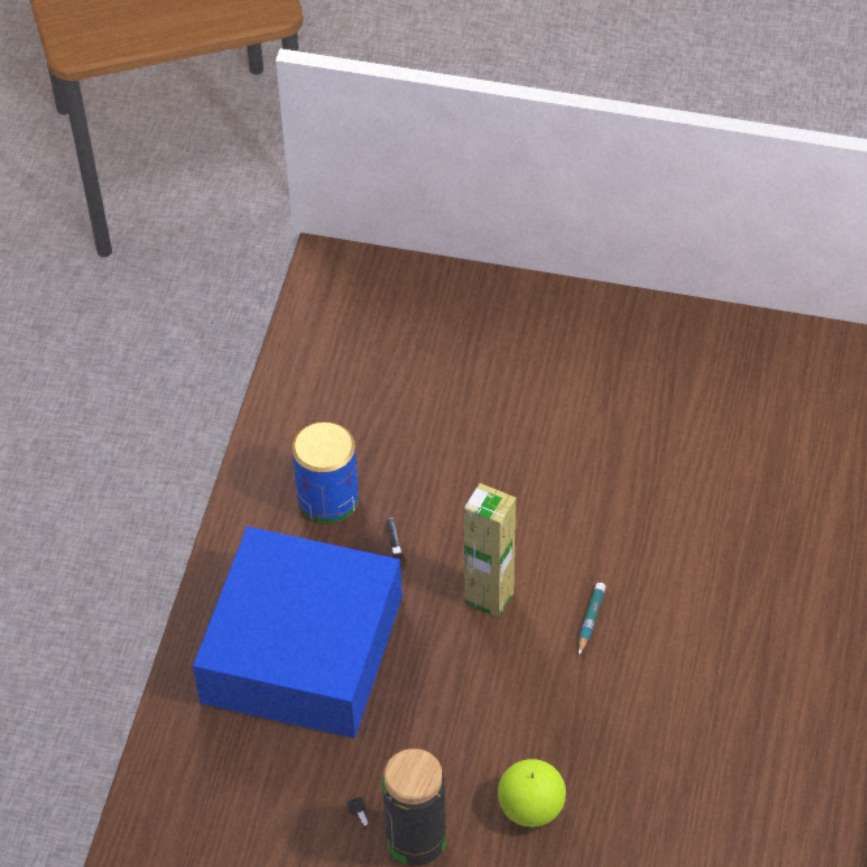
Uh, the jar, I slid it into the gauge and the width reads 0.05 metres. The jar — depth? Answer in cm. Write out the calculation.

Real size ≈ 5.0 cm (given)
Endpoints: (385, 808), (444, 805)
Apparent size = √((444 − 385)² + (808 − 805)²) = 59 px
Focal length ≈ 2290 px
Distance = focal length × real size ÷ apparent size = 2290 × 5.0 ÷ 59 = 194.1 cm
